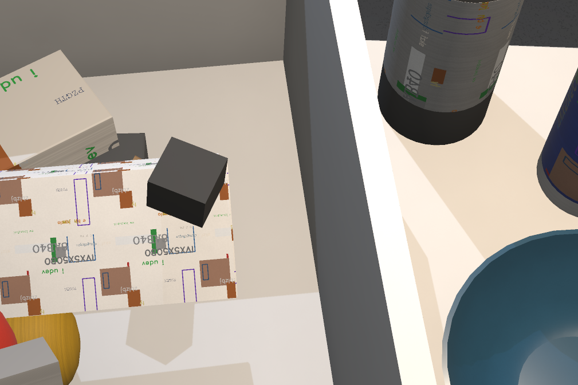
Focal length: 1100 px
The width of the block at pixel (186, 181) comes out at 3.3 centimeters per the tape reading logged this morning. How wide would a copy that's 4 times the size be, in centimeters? 13.2 centimetres
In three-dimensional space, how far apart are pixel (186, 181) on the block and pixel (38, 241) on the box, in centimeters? 8.2 centimetres
